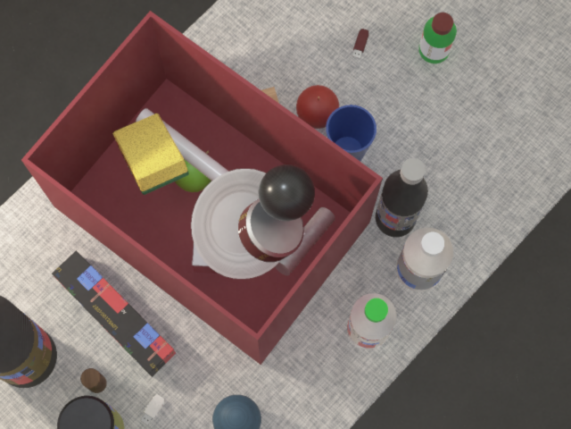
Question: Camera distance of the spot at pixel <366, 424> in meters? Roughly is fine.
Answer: Approximately 2.3 meters.

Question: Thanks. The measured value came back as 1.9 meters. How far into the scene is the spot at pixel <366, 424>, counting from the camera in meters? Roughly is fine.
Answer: I'll go with the given 1.9 meters.

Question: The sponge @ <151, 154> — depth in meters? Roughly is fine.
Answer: That's 1.3 meters.

